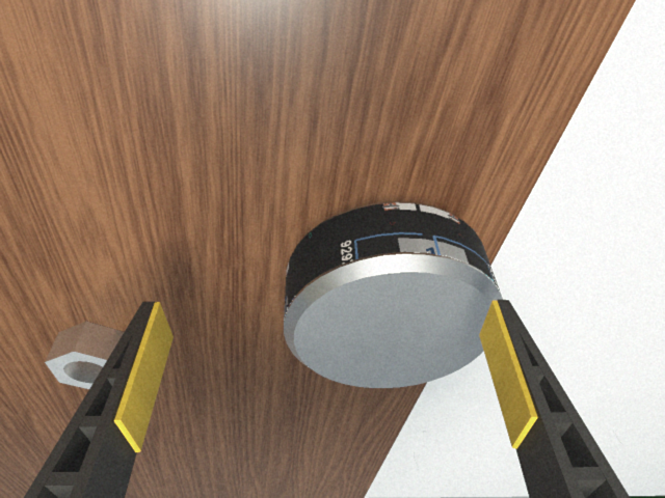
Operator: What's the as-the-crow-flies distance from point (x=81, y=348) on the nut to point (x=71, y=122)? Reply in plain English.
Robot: I'd say 111 mm.
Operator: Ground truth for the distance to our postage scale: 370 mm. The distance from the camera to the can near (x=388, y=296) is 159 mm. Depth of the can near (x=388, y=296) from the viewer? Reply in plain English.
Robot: Based on your figure, 159 mm.
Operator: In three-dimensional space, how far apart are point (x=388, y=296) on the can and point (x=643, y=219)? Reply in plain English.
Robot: I get 116 mm.
